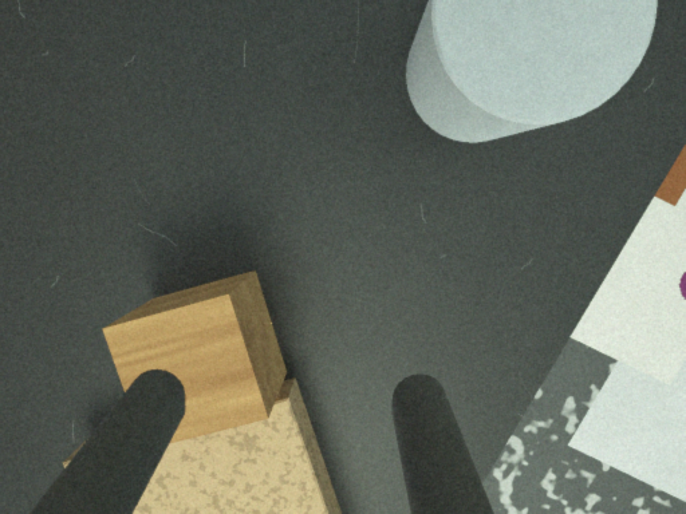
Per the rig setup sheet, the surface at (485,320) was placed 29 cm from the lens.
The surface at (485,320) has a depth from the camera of 29 cm.
